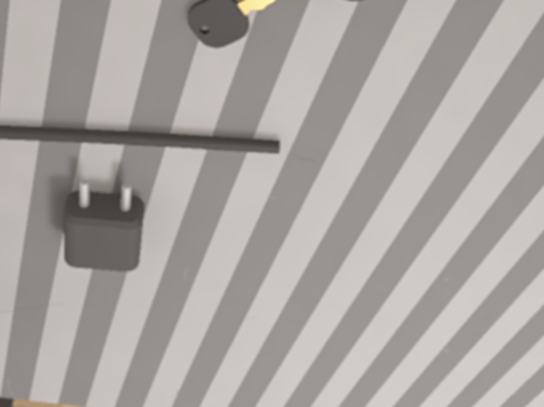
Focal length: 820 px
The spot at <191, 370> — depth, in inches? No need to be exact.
21 inches

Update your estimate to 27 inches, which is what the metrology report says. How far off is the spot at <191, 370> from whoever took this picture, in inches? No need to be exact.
27 inches

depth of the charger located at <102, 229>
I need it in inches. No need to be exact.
20 inches

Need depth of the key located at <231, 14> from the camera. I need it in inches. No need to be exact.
17 inches

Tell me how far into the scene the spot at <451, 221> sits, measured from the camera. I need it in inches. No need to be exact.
22 inches

